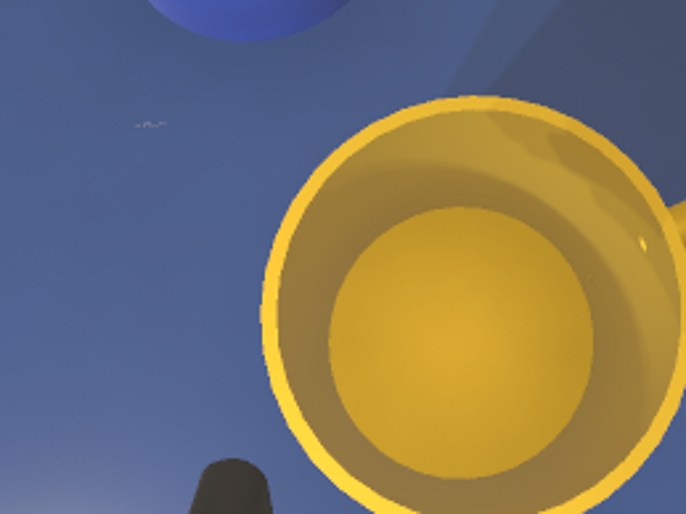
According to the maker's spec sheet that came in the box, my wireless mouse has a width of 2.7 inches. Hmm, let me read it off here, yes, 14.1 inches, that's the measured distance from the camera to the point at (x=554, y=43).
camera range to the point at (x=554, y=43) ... 14.1 inches
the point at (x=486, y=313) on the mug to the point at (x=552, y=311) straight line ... 0.9 inches
